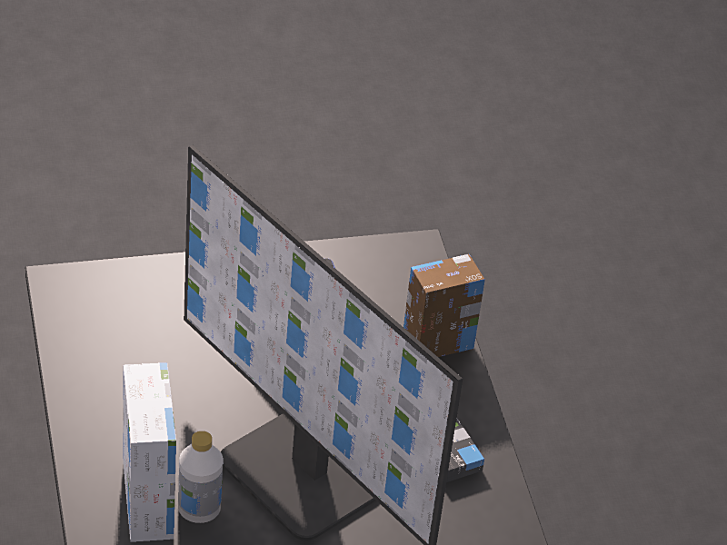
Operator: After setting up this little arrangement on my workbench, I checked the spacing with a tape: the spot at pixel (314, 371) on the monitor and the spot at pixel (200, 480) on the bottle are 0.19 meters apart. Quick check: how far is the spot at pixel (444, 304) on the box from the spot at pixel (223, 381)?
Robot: 0.3 meters.
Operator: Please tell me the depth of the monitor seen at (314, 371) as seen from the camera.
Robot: 2.52 meters.
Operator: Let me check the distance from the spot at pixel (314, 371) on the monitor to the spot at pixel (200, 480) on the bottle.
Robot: 0.19 meters.
